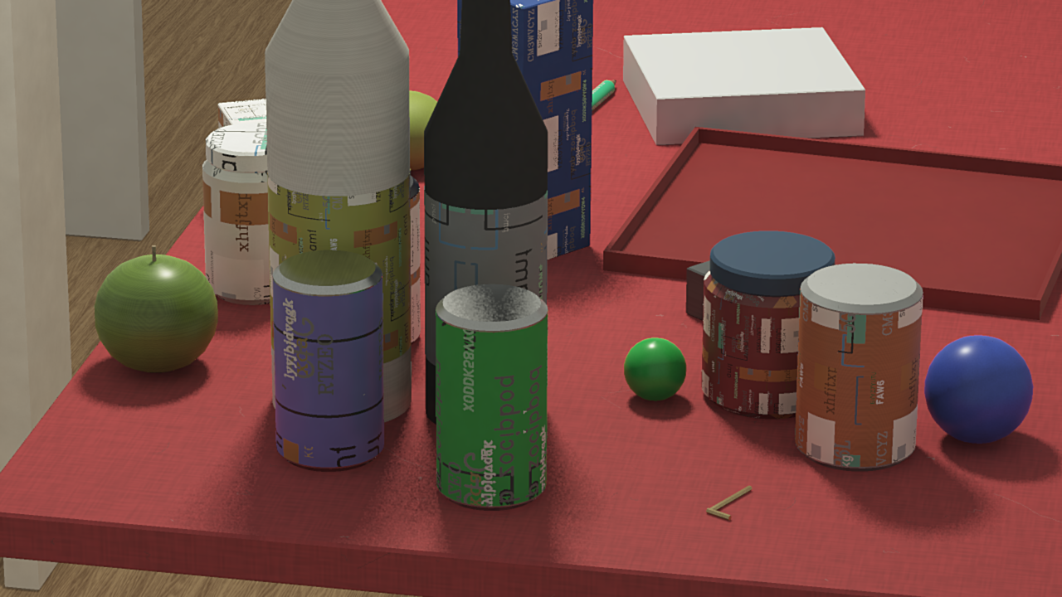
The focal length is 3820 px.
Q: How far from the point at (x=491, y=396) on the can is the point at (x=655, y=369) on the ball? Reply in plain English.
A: About 19 centimeters.
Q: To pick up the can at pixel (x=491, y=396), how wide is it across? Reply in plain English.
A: It's about 7 centimeters across.
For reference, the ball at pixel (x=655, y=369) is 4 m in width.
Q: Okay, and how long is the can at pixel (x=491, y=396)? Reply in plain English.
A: Around 13 centimeters, longest side.
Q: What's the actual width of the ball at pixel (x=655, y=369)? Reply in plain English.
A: That 4 m doesn't fit this picture. I'd estimate 4 centimeters.
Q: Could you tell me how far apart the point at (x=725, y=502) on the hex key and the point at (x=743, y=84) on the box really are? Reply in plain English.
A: I get 66 centimeters.
